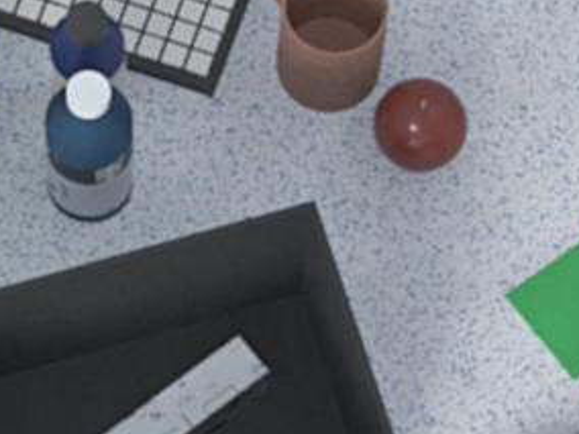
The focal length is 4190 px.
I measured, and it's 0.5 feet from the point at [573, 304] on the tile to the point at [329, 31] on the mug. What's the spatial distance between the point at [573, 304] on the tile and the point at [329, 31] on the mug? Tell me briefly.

0.5 feet

